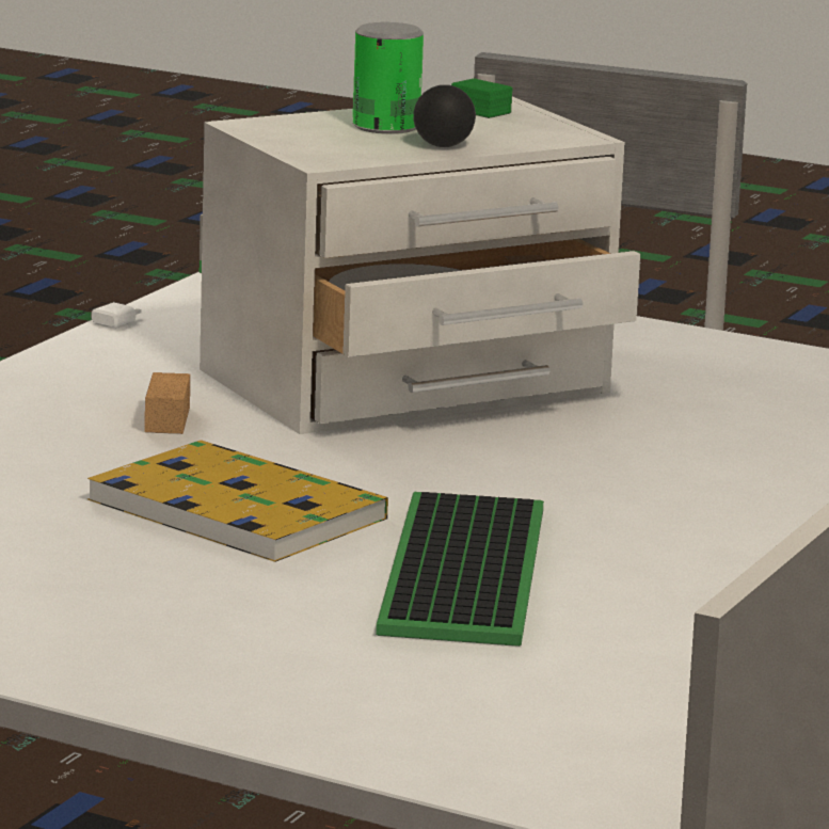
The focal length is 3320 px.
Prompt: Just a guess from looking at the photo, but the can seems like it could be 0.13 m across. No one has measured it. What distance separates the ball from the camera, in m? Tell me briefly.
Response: That's 3.51 m.

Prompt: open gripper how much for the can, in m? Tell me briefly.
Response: The can: about 0.07 m.

